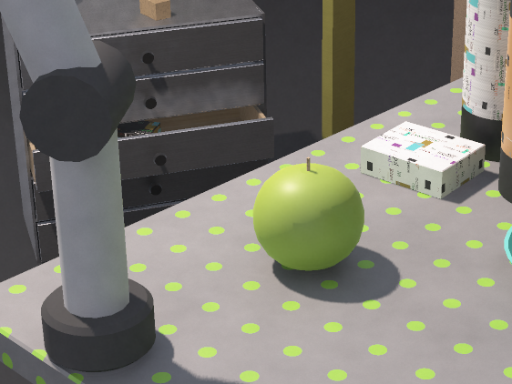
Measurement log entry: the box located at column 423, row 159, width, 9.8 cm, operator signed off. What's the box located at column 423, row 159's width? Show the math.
Physical span = 9.8 cm (given)
No estimate is needed, so the answer is 9.8 cm.
